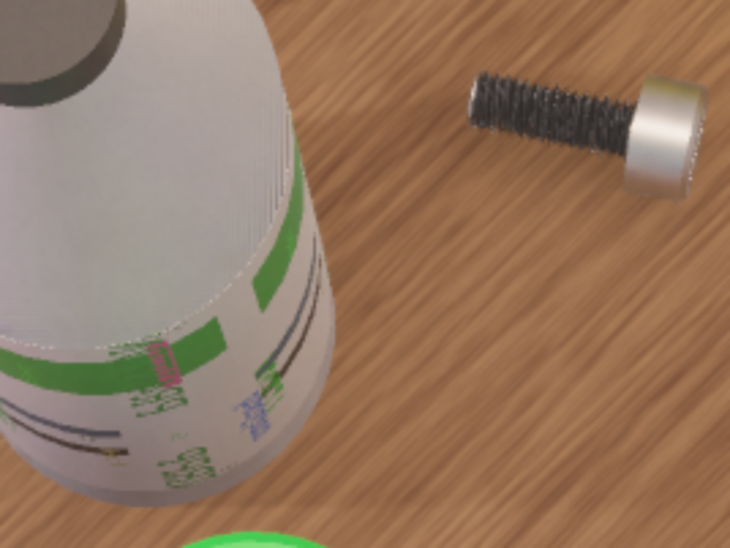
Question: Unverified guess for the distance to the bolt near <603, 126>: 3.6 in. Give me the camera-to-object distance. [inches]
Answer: Estimated at 39.1 in.

